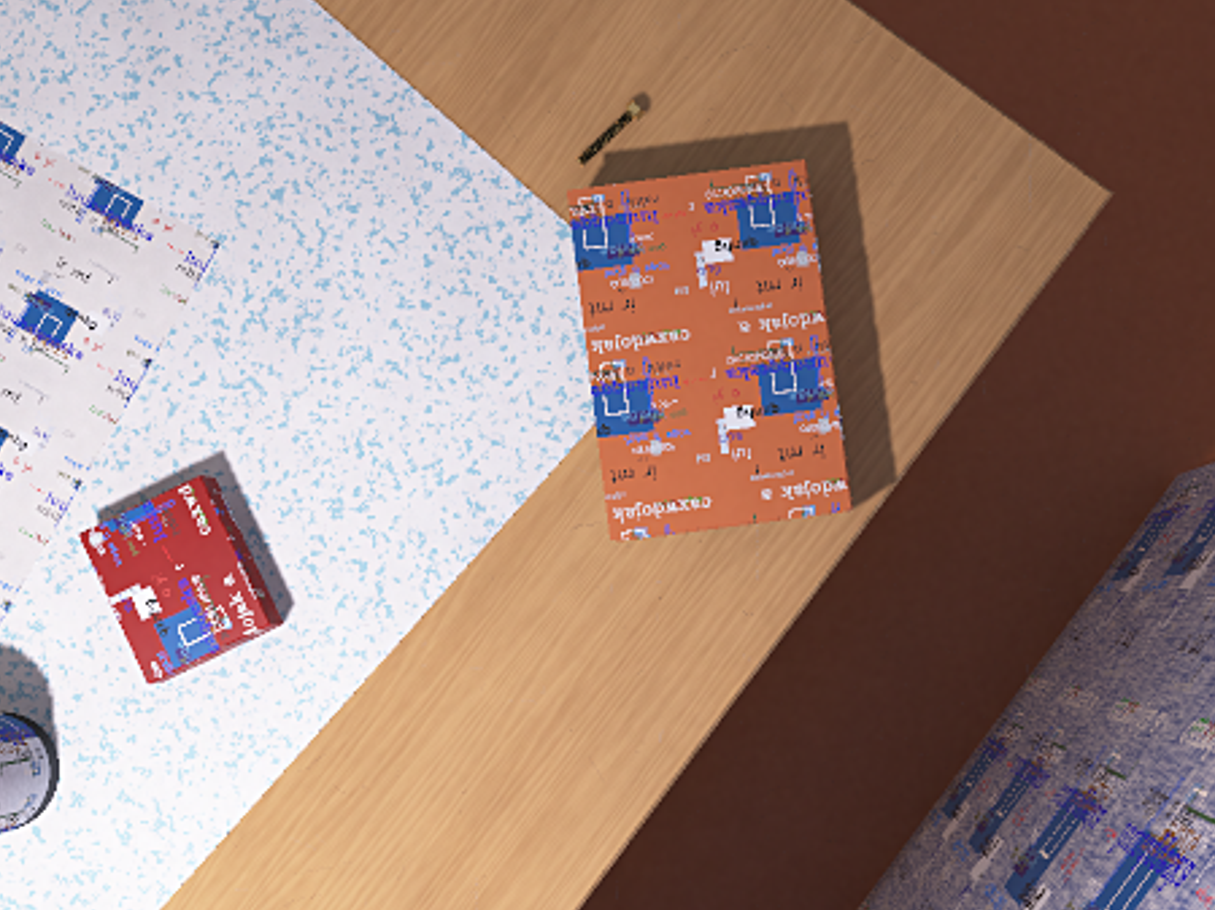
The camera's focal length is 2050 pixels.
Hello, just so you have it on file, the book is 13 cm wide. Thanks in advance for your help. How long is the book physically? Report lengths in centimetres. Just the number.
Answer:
19.1
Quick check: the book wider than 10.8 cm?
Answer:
Yes.
